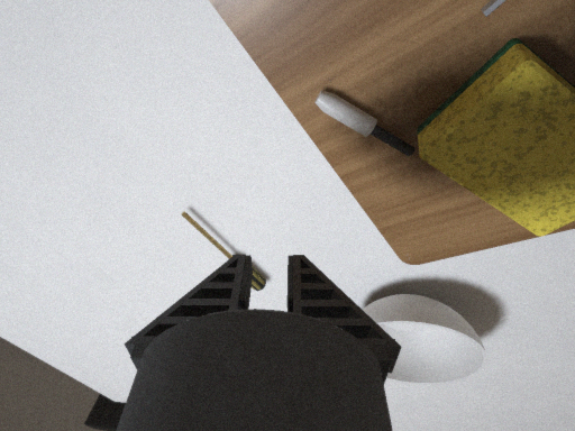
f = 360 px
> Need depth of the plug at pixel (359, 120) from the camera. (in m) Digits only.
0.199
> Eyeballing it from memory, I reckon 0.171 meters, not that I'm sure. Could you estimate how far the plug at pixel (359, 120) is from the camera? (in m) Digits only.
0.199
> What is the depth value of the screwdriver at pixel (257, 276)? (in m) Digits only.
0.336
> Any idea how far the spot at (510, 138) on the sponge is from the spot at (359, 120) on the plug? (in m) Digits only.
0.074
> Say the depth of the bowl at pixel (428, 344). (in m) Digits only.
0.352
